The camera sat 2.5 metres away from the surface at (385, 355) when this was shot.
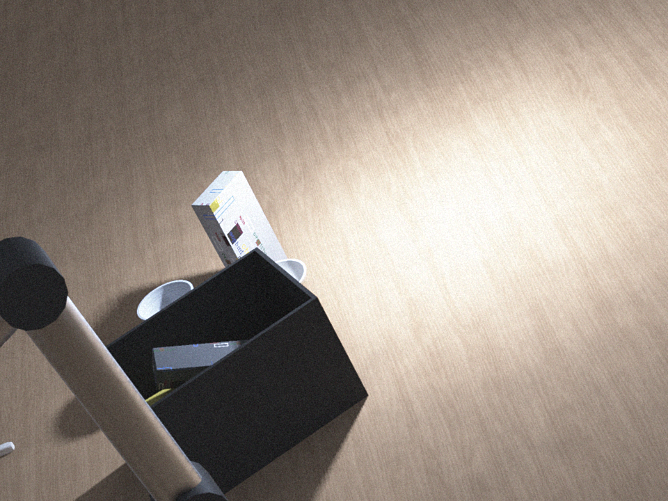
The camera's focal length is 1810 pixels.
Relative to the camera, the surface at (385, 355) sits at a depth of 2.5 metres.
